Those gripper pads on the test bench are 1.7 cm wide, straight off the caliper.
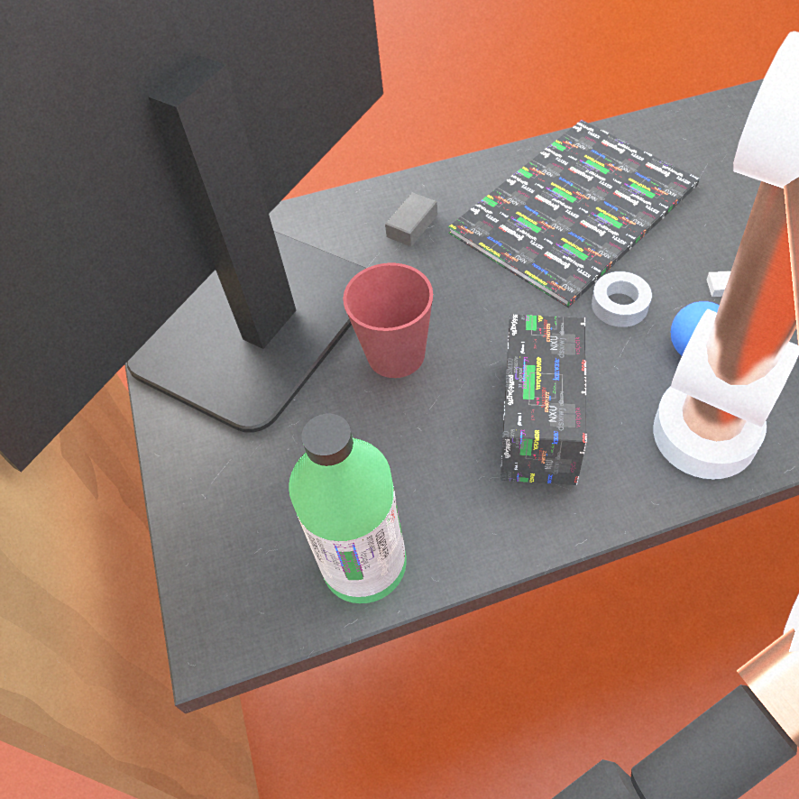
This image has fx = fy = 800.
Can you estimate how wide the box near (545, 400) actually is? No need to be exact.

The box near (545, 400): about 6 cm.

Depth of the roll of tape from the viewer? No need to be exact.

80 cm, roughly.

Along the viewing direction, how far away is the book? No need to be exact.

About 86 cm from the camera.

